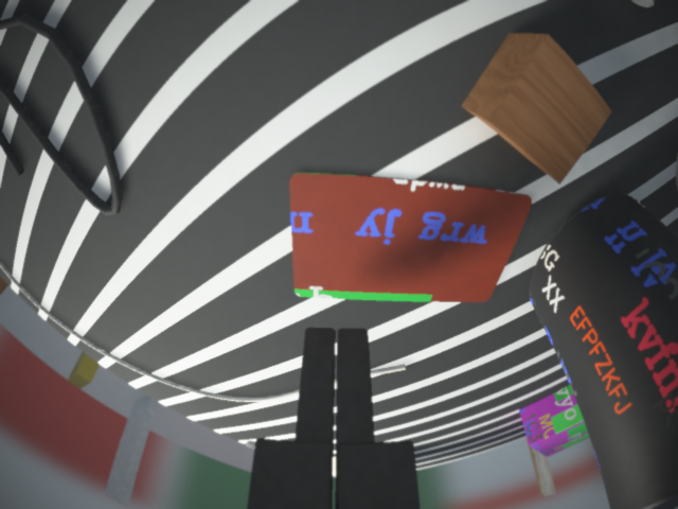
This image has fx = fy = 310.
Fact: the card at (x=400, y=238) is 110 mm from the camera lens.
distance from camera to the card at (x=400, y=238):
110 mm
